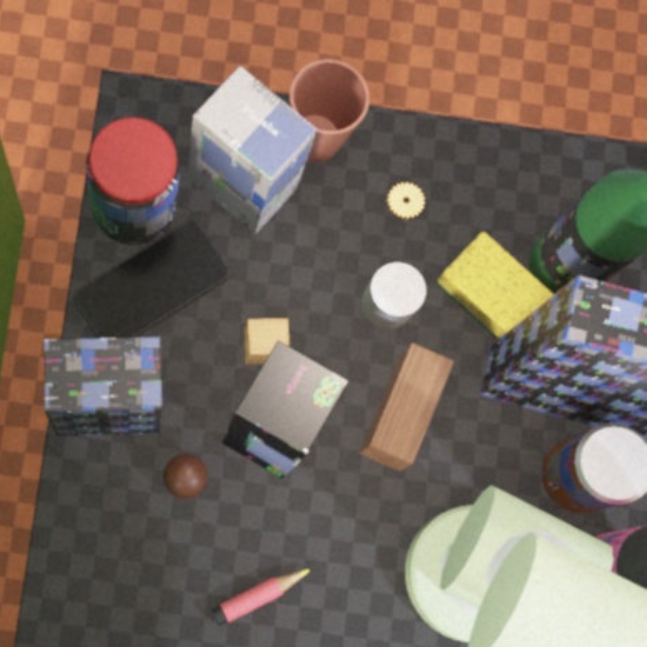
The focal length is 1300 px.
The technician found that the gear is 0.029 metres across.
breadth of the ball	0.033 metres
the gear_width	0.029 metres
